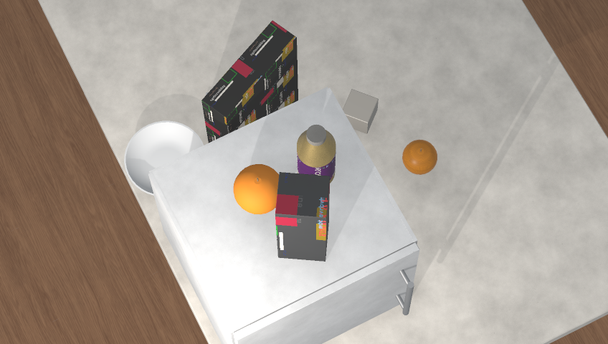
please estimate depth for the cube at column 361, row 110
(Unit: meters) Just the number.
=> 2.84
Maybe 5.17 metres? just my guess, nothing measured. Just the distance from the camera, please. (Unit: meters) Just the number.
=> 2.84
